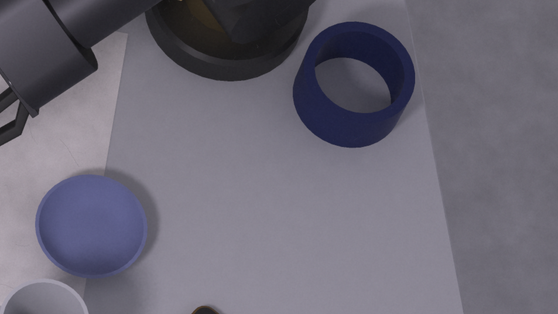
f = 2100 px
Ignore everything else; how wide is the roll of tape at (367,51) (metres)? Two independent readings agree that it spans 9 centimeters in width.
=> 0.09 metres
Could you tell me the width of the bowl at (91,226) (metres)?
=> 0.09 metres
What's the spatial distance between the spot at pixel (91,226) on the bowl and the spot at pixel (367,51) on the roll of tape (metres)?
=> 0.28 metres
